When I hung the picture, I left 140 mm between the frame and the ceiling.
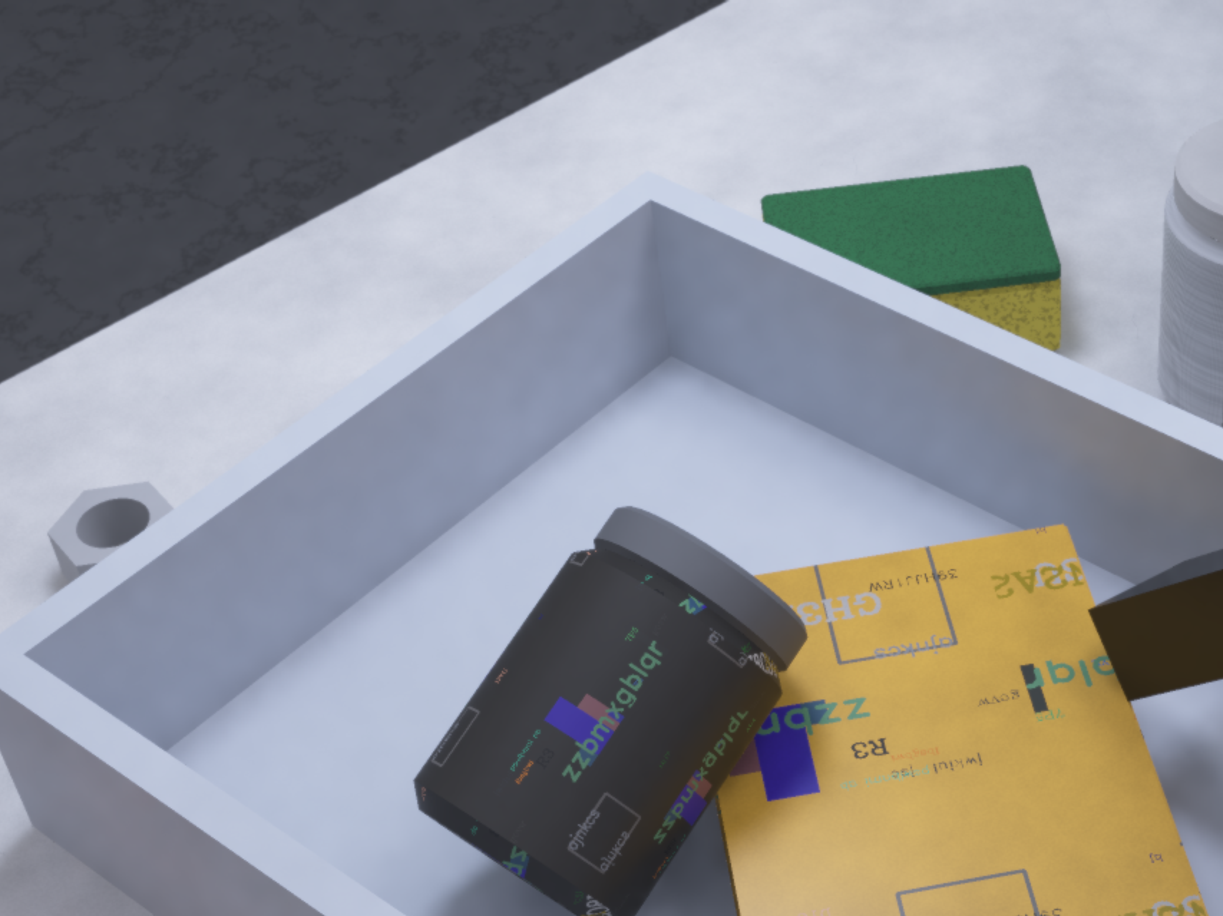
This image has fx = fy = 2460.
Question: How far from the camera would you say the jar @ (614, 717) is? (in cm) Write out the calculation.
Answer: Physical size ≈ 10.5 cm
Endpoints: (509, 869), (720, 553)
Apparent size = √((720 - 509)² + (869 - 553)²) = 380 px
Depth = focal length · physical size / apparent size = 2460 · 10.5 / 380 = 68.0 cm
